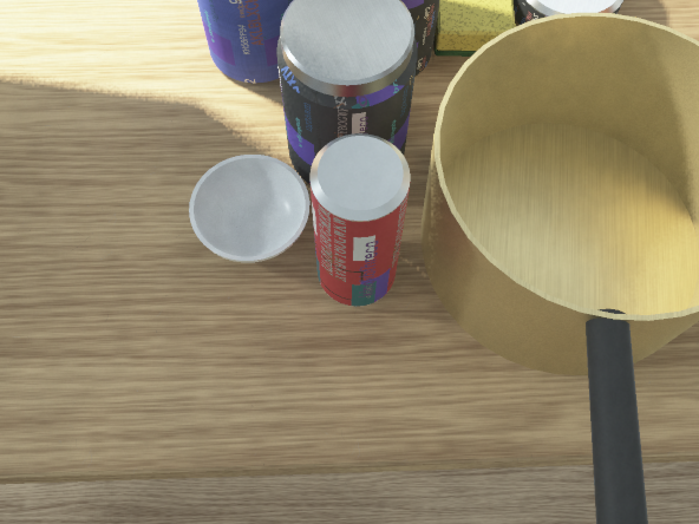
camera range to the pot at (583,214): 21.2 inches
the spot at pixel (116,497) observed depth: 51.5 inches
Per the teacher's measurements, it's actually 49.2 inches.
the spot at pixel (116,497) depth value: 49.2 inches
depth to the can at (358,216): 14.8 inches
